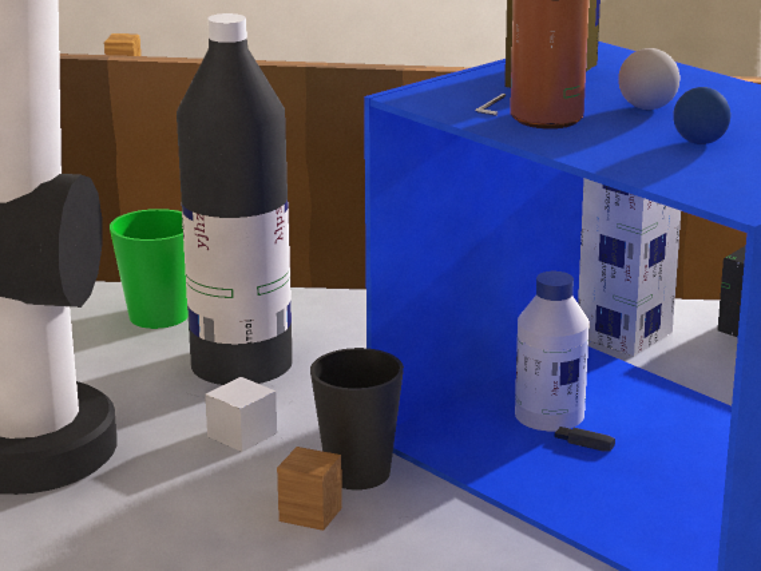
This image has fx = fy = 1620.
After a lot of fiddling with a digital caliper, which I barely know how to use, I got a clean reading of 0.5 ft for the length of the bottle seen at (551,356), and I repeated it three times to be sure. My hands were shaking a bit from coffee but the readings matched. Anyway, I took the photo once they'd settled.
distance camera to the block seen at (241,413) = 4.9 ft.
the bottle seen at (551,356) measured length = 0.5 ft.
